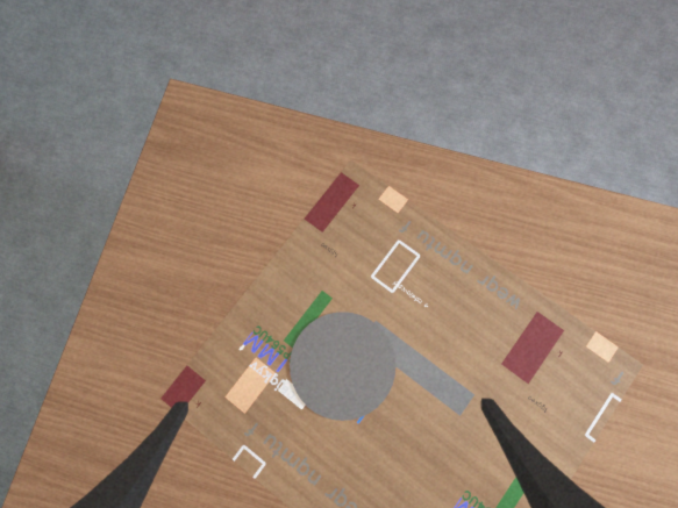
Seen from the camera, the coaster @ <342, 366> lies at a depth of 17.6 inches.
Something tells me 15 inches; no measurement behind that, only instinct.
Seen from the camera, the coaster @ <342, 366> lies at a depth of 17.6 inches.
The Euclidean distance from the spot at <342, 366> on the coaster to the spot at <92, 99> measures 59.5 inches.
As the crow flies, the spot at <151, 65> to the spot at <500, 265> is 59.2 inches.
